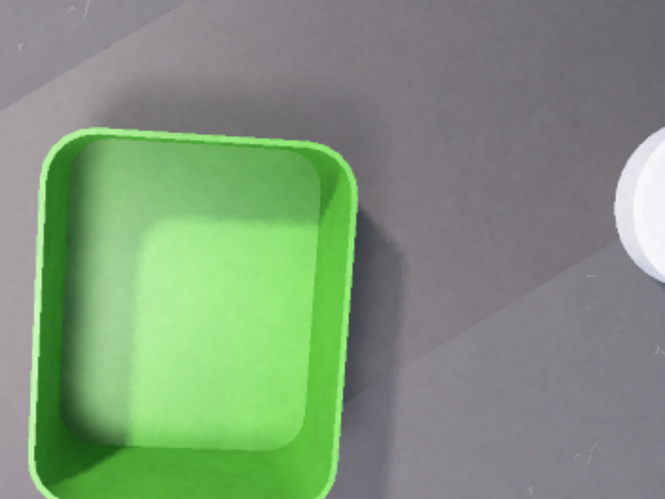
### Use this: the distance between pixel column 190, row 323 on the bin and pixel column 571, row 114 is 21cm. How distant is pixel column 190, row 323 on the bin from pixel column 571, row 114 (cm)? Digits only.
21

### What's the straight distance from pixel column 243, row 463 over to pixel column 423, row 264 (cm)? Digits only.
12.8

